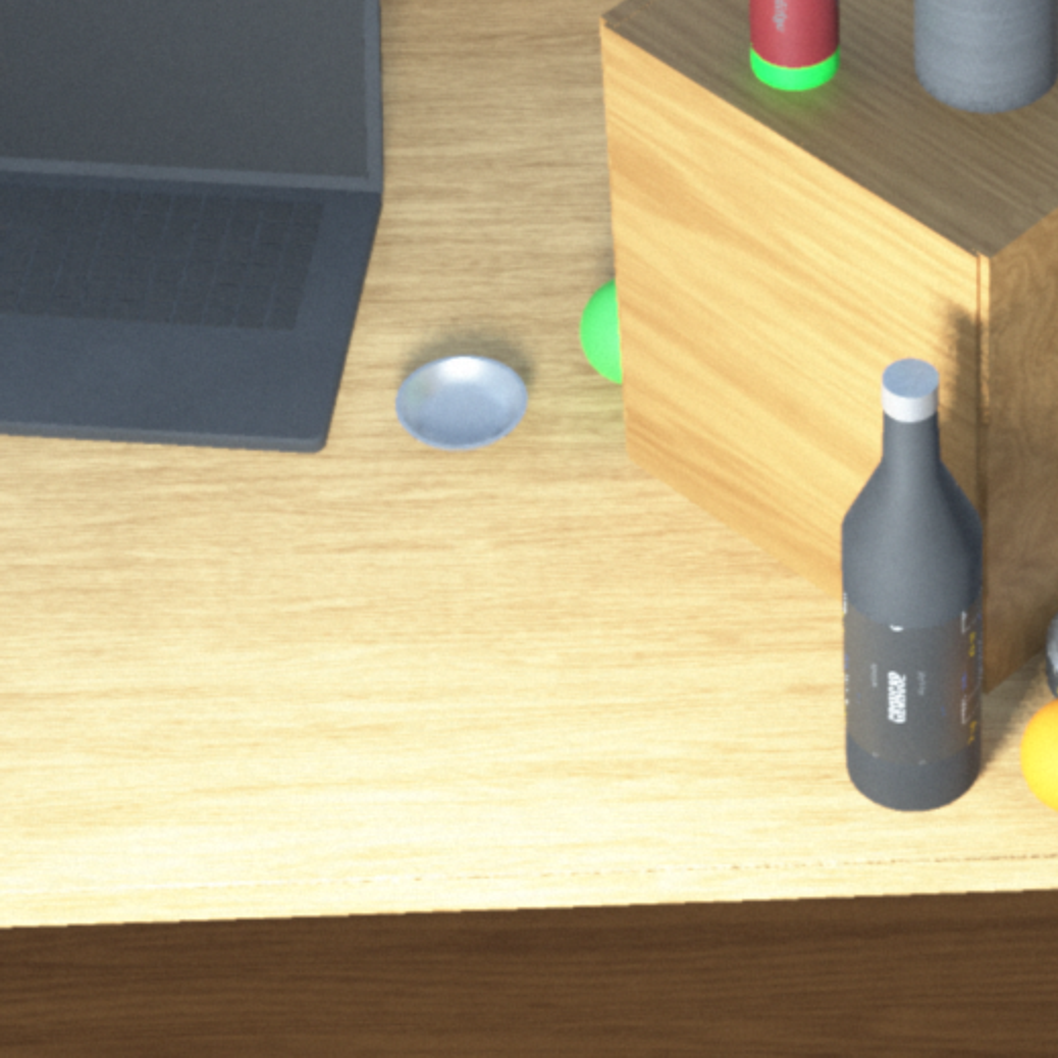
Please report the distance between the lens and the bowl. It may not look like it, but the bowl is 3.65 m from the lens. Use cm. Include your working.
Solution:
Depth ≈ 365.0 cm (given)
No estimate is needed, so the answer is 365.0 cm.
